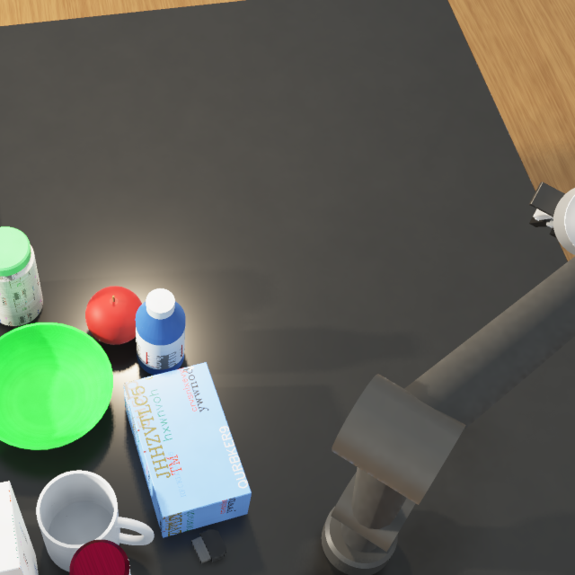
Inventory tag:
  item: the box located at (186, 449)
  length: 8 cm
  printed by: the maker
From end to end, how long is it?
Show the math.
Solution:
Actual size ≈ 8.0 cm, as given
No estimate is needed, so the answer is 8.0 cm.
